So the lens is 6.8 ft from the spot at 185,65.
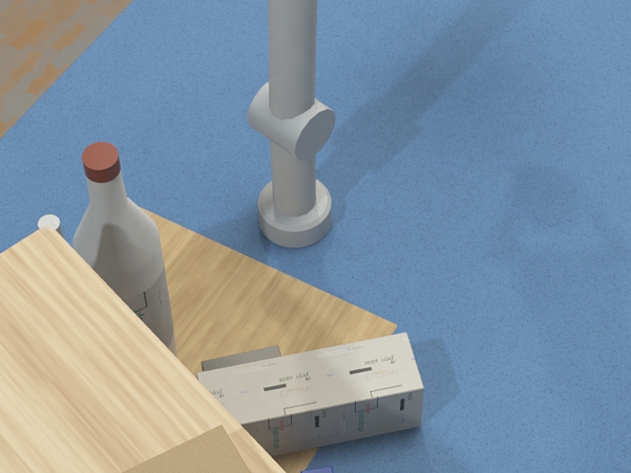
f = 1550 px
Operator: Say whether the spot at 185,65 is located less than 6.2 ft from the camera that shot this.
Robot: Nope.
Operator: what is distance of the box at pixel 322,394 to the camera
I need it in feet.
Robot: Approx. 5.5 ft.
